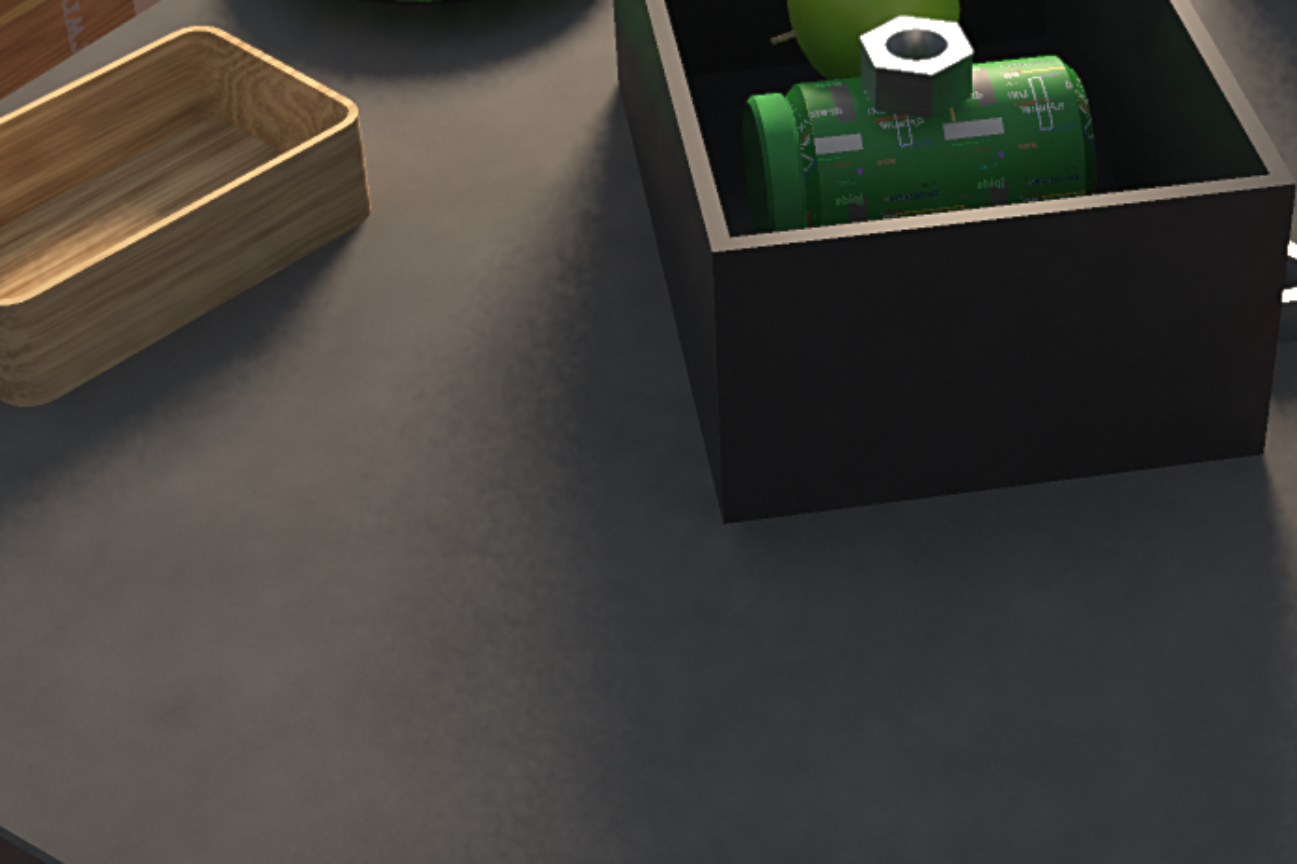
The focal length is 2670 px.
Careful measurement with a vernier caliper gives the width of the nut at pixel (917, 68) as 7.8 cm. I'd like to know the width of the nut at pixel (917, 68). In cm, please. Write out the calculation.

True size = 7.8 cm (from the question)
Answer: 7.8 cm
